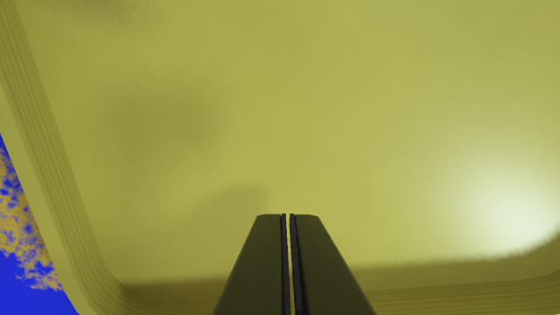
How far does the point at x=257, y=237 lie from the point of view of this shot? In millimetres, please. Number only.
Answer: 108
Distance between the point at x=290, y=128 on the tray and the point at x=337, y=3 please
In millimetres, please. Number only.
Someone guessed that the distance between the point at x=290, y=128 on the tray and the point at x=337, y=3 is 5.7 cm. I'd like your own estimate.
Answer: 56
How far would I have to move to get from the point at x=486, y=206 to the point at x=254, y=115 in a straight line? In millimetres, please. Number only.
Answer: 124
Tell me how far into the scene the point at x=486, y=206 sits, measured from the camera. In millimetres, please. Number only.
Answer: 199
